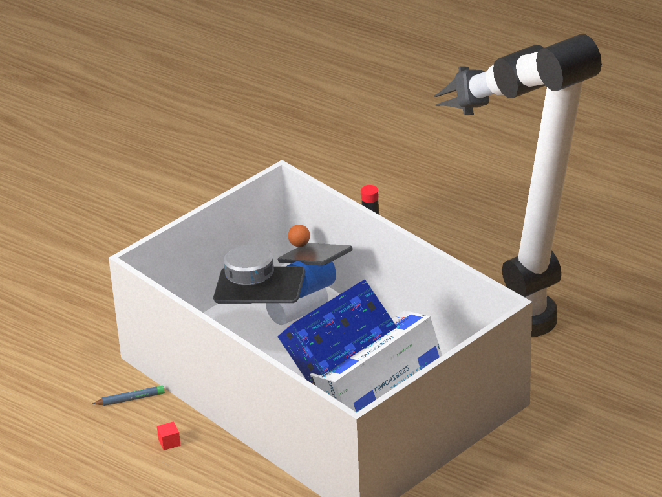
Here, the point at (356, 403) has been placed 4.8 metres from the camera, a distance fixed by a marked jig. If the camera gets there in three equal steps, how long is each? 1.6 metres
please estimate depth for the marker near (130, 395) approx. 5.1 metres
